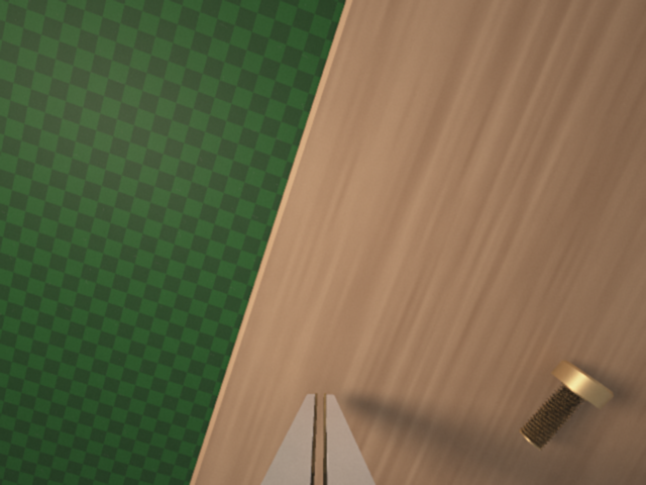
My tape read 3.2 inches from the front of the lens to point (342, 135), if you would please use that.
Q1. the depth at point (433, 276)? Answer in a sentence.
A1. It's 3.4 inches away.

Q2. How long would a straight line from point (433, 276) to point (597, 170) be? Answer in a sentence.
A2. I get 2.1 inches.

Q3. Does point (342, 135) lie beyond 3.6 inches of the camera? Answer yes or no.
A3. no

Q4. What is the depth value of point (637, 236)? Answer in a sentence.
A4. That's 3.4 inches.

